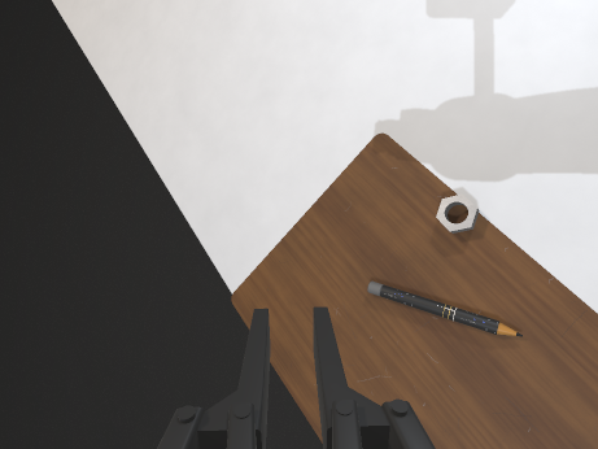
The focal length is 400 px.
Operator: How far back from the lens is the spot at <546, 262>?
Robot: around 34.7 centimetres
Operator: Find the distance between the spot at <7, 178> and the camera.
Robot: around 227.2 centimetres
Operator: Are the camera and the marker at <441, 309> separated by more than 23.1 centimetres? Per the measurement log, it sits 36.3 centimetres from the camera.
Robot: yes
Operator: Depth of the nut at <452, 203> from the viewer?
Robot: around 36.7 centimetres
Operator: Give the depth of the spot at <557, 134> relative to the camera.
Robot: around 34.5 centimetres
